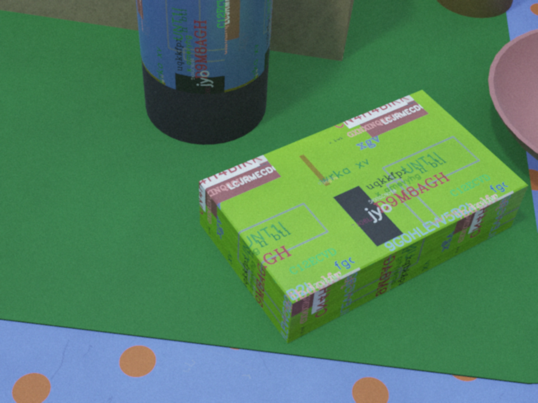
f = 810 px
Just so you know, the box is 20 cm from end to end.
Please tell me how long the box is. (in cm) 20 cm
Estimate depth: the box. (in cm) 53.9 cm
